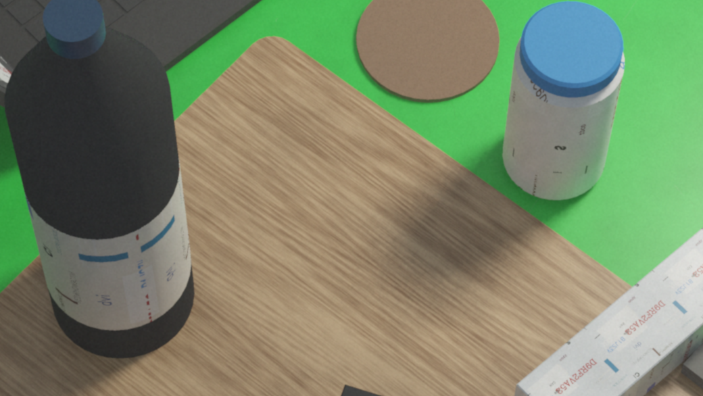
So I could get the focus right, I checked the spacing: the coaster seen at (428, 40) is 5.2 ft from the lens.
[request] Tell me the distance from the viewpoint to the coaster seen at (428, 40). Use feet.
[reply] 5.2 ft
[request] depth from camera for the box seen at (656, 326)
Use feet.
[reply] 4.7 ft
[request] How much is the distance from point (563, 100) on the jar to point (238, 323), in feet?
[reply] 0.8 ft
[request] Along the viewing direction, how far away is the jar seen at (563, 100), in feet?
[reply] 4.7 ft
